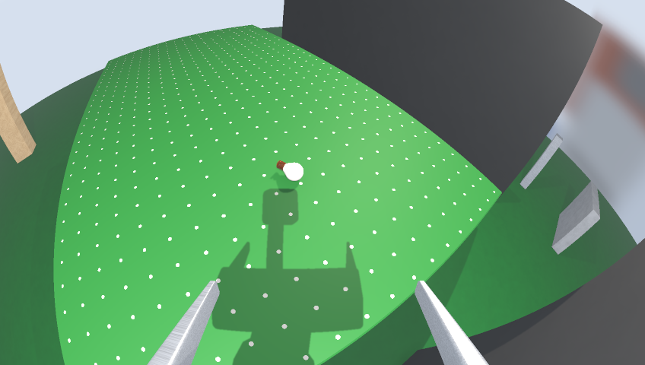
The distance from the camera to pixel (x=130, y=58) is 0.67 meters.
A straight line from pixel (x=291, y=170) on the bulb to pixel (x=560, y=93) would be 0.58 meters long.
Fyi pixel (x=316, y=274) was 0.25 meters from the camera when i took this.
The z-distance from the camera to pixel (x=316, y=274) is 0.25 meters.
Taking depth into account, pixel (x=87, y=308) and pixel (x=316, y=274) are 0.29 meters apart.
